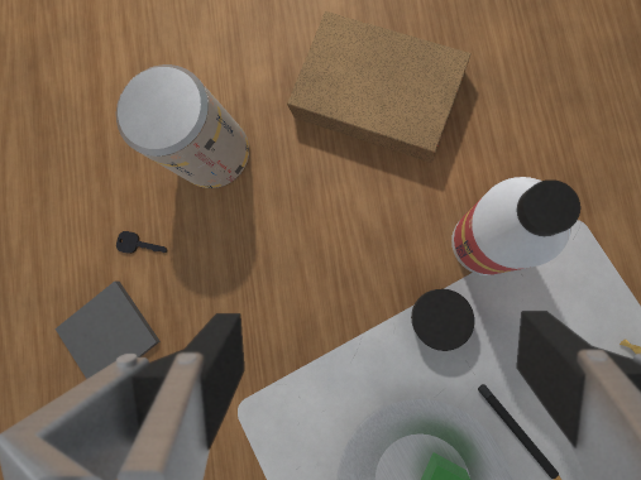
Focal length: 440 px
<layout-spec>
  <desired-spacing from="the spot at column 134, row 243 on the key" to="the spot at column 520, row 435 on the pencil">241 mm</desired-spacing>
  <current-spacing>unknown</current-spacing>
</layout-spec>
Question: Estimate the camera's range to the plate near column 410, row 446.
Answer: Measured from the camera, the plate near column 410, row 446 is 378 mm away.

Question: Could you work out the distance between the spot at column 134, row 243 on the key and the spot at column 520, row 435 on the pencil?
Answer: The spot at column 134, row 243 on the key and the spot at column 520, row 435 on the pencil are 394 mm apart.

